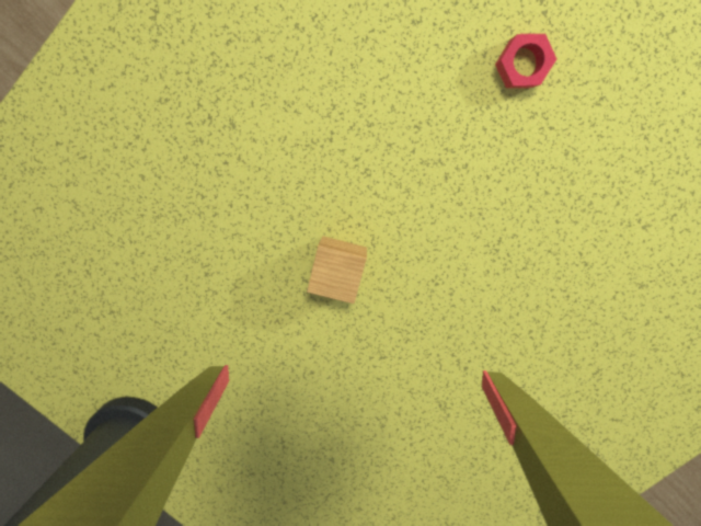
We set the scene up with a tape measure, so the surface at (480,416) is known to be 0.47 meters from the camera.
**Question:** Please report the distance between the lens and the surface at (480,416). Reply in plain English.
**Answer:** Based on your figure, 0.47 meters.

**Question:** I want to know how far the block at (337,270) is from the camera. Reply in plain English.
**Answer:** The camera is 0.391 meters from the block at (337,270).

